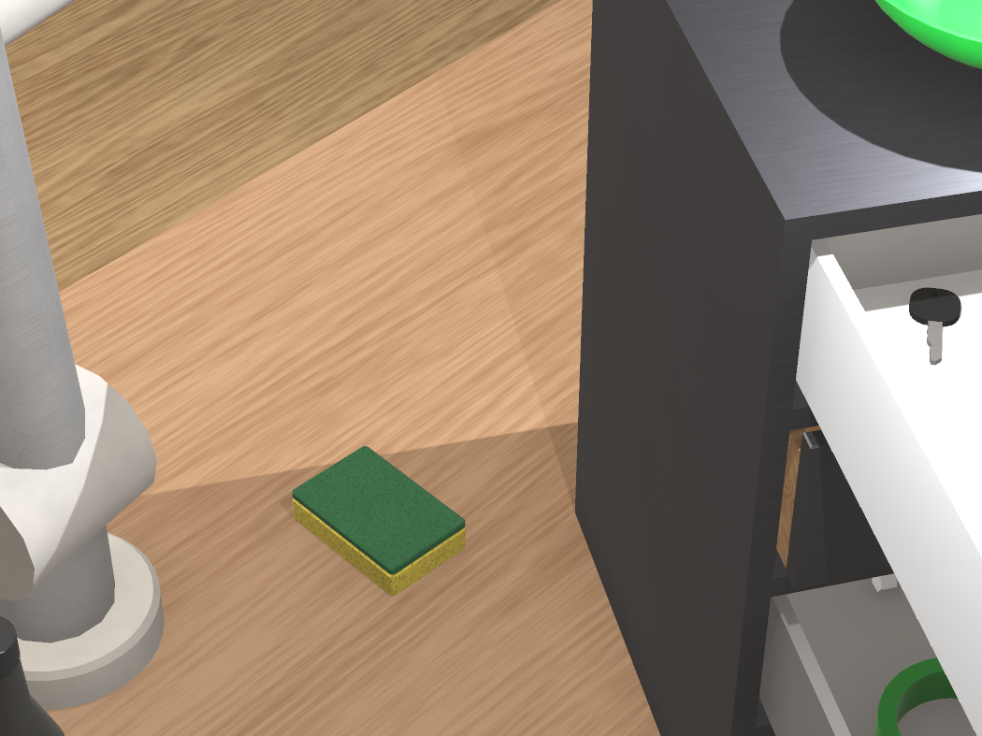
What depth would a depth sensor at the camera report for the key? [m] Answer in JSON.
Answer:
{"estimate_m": 1.21}
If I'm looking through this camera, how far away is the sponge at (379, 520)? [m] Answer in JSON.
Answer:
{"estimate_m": 1.58}
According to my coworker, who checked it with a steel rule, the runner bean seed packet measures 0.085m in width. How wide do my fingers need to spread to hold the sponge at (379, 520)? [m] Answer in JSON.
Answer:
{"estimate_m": 0.07}
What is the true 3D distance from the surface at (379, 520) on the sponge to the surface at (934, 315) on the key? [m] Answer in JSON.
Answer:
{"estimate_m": 0.51}
